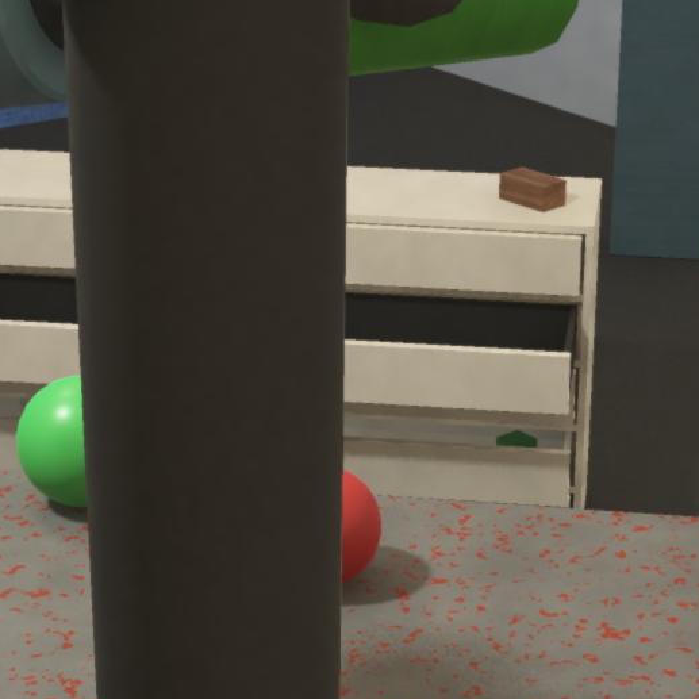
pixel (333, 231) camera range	477 millimeters.
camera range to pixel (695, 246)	3659 millimeters.
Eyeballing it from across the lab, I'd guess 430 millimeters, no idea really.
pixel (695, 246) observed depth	3659 millimeters.
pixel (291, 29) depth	446 millimeters.
